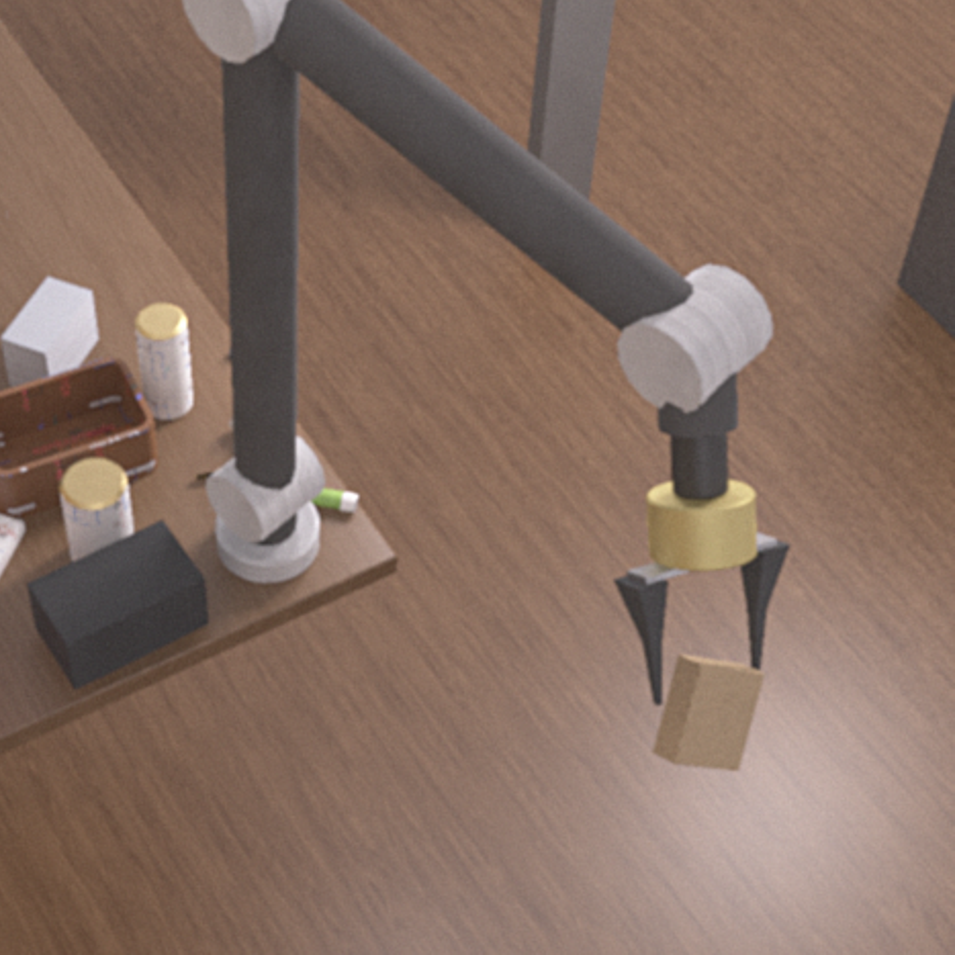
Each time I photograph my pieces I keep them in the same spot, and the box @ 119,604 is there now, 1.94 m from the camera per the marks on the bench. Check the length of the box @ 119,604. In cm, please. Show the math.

Distance from the camera: about 194.0 cm, as given
Opposite edges: (43, 640), (195, 564)
Span in the image = sqrt((195 - 43)^2 + (640 - 564)^2) = 170 px
Focal length: about 1990 px
True span = distance from the camera * span in the image / focal length = 194.0 * 170 / 1990 = 16.6 cm
